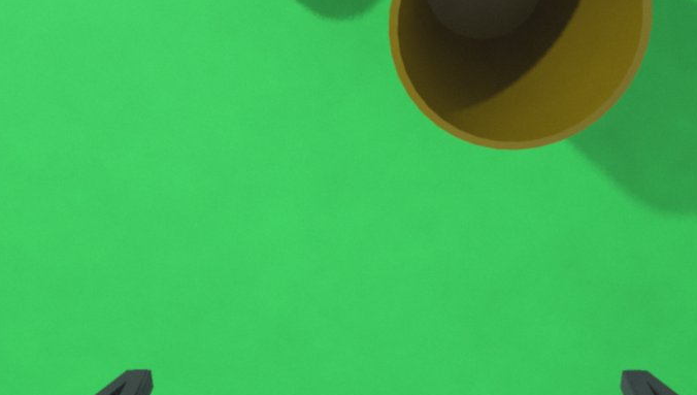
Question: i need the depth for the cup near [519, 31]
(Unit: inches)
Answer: 13.9 inches

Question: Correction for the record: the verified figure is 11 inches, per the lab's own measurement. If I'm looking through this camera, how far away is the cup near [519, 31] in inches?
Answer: 11 inches

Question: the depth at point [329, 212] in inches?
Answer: 12.7 inches

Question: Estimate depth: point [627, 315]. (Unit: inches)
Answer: 13.2 inches

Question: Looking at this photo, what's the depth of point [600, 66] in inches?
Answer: 8.6 inches

